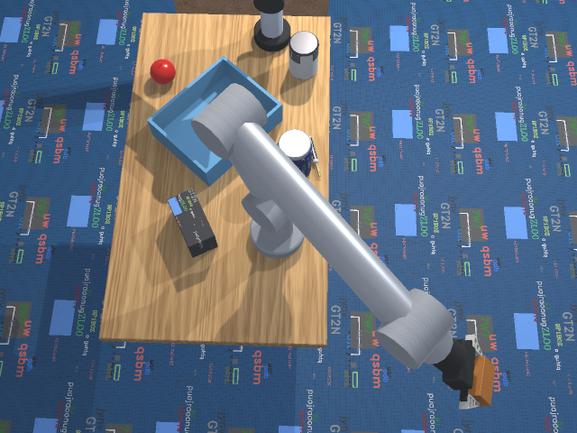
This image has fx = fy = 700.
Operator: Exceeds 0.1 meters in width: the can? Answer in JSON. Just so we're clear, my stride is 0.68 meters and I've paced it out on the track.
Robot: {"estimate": false}
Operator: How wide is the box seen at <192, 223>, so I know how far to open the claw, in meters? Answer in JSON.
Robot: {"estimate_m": 0.06}
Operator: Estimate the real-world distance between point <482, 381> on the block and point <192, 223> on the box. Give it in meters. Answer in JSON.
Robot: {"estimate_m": 0.7}
